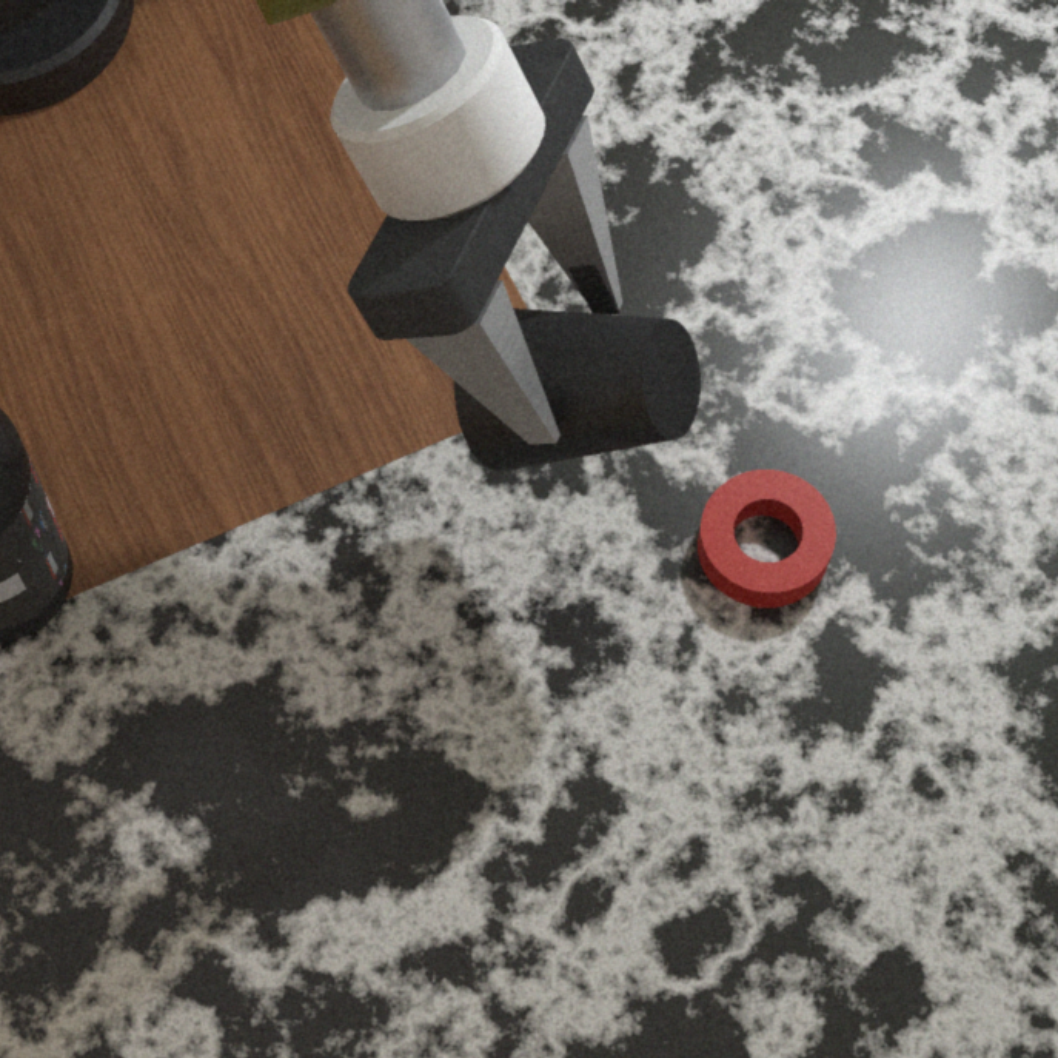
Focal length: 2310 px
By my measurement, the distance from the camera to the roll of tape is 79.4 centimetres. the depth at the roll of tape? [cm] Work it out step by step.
Distance from the camera = 79.4 cm (given)
No estimate is needed, so the answer is 79.4 cm.
